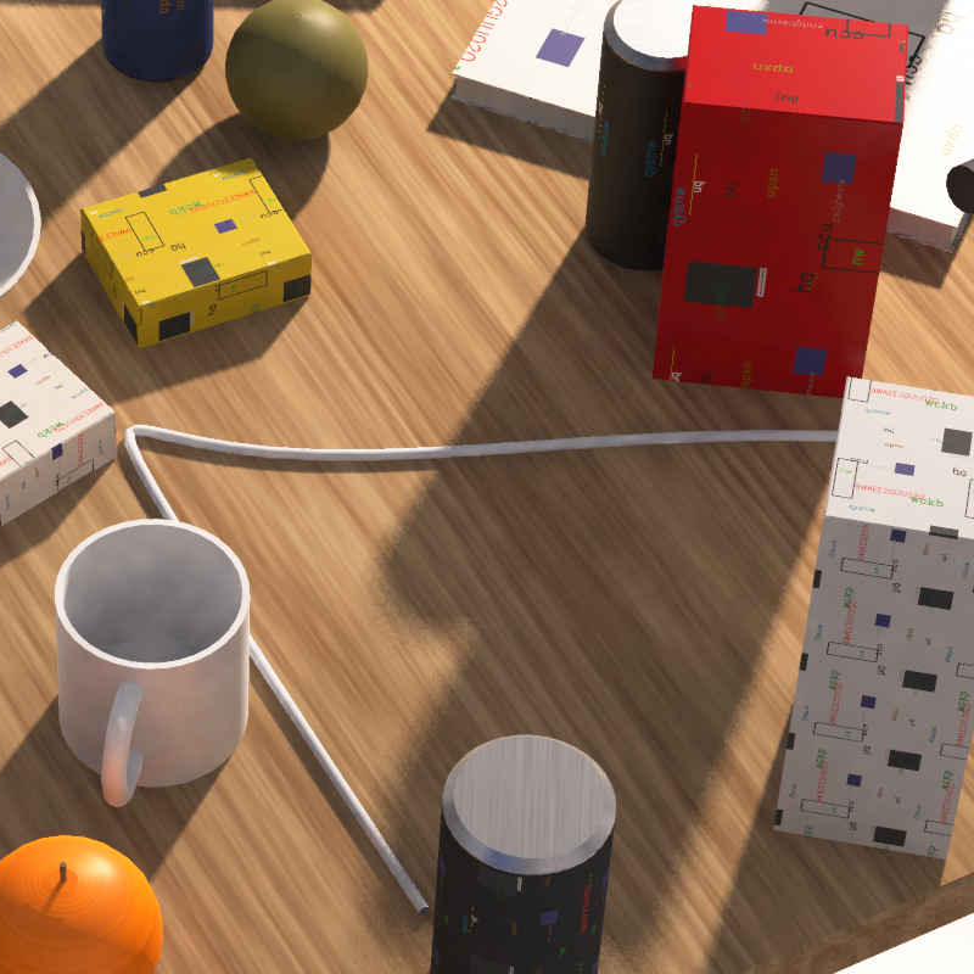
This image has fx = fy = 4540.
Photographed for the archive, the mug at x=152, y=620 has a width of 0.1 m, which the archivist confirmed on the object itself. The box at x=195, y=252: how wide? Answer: 0.12 m
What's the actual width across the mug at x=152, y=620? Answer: 0.1 m
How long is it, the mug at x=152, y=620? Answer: 0.14 m
